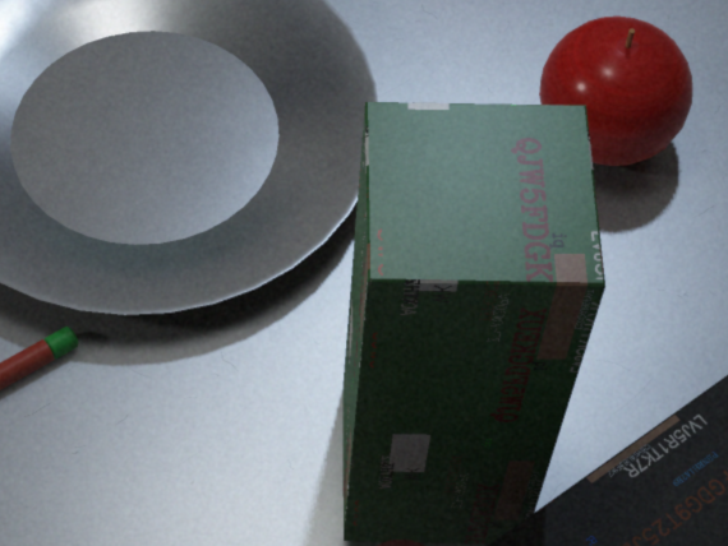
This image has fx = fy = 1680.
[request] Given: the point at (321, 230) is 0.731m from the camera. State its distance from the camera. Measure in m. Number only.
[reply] 0.731
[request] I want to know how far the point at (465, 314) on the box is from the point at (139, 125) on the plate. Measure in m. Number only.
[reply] 0.295
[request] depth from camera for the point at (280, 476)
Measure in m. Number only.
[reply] 0.689
